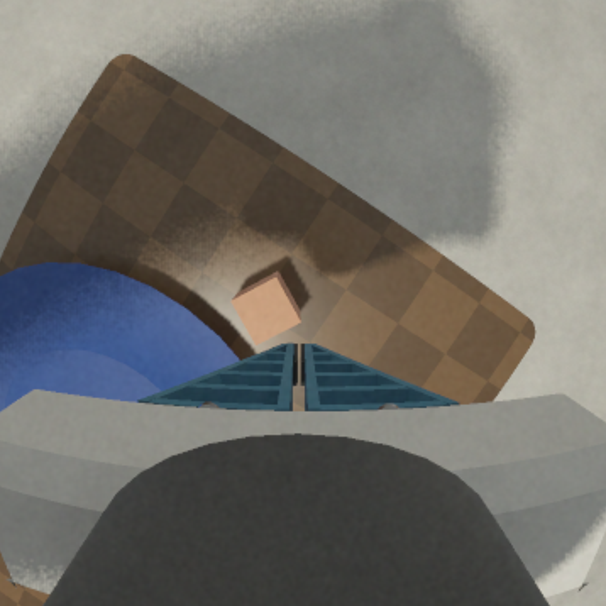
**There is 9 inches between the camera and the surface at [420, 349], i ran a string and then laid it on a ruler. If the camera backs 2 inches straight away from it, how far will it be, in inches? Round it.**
Going by the figure you gave, it's 11 inches.

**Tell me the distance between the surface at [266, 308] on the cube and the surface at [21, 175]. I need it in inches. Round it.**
6 inches

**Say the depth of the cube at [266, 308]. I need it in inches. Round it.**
The depth is 8 inches.

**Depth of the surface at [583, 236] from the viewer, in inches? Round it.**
It's 9 inches away.

